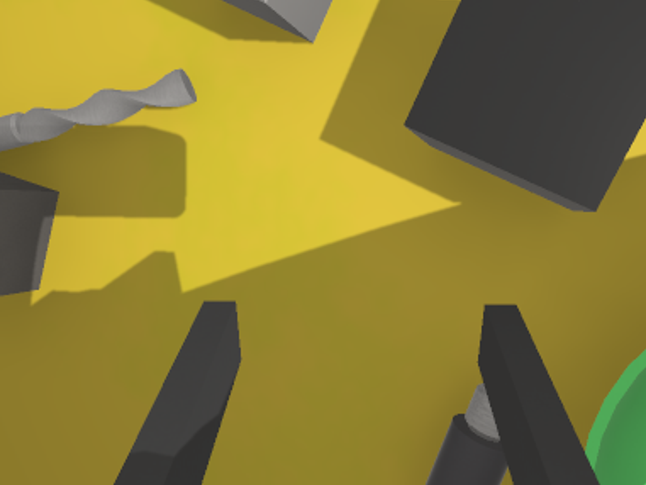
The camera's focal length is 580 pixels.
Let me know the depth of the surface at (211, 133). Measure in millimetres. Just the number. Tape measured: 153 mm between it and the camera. 153
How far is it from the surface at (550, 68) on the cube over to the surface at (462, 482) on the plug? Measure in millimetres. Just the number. 86
